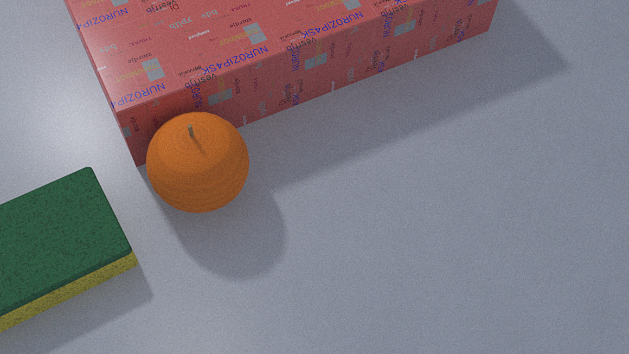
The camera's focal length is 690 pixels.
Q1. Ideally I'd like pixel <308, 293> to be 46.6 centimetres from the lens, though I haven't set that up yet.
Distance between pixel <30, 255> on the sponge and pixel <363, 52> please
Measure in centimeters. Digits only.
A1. 24.1

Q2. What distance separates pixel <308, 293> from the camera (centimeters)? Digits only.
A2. 40.5

